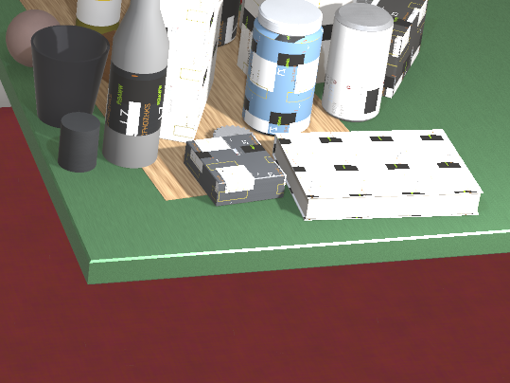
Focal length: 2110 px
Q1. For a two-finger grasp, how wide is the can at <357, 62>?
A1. 0.06 meters.

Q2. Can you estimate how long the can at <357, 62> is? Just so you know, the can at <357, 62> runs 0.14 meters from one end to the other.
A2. 0.14 meters.

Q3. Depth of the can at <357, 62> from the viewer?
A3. 2.46 meters.

